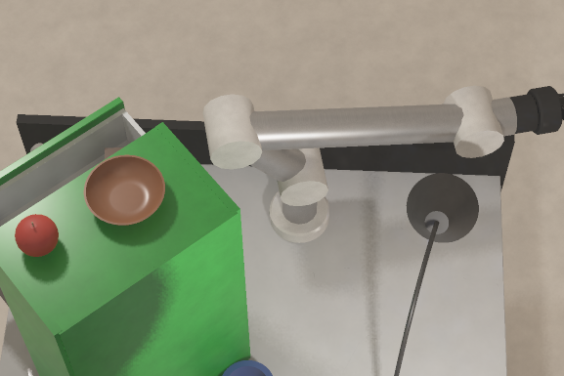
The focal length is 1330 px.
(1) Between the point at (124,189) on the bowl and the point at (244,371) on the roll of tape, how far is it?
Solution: About 0.57 m.
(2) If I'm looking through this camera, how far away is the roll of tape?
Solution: About 2.43 m.
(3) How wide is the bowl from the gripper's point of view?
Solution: About 0.12 m.
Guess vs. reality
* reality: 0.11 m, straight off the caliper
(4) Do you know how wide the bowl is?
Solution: 0.11 m.
